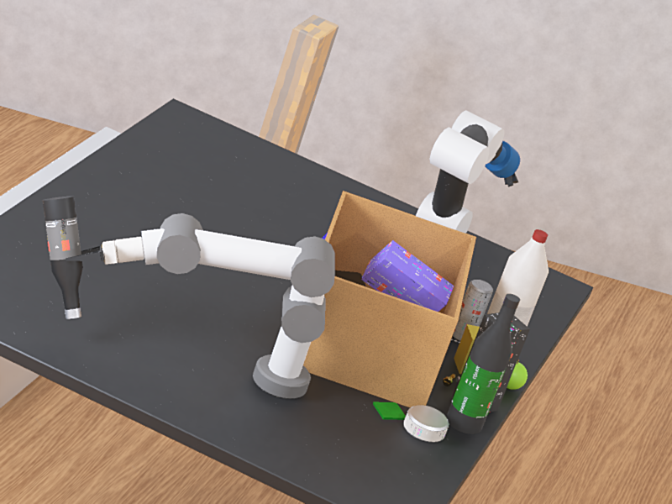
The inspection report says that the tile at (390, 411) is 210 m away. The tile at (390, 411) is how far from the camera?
That 210 m doesn't fit this picture. I'd estimate 4.29 m.
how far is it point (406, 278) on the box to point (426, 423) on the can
Roughly 0.37 m.
